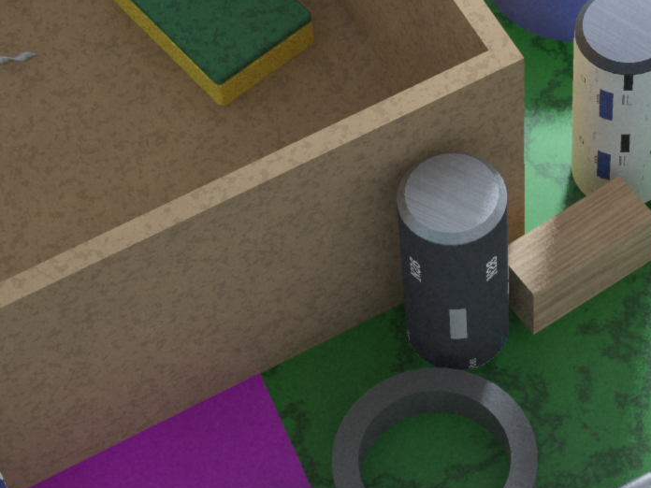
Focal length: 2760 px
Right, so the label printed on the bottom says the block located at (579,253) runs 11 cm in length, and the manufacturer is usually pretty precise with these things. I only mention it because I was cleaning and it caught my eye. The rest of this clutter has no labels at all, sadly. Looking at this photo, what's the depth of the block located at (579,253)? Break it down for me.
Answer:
Real size ≈ 11.0 cm, as given
Edges: (509, 296), (648, 208)
Size in the image = √((648 − 509)² + (296 − 208)²) = 165 px
Depth = focal length × real size ÷ size in the image = 2760 × 11.0 ÷ 165 = 184.0 cm
